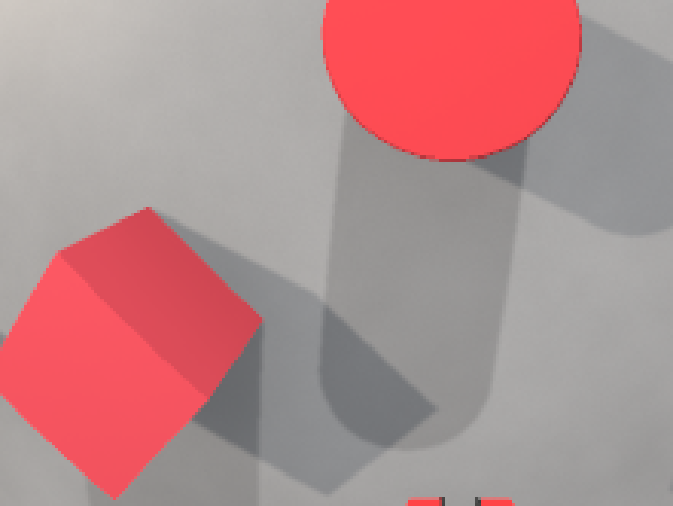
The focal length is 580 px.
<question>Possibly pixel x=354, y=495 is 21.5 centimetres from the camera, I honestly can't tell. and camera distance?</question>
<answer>17.2 centimetres.</answer>
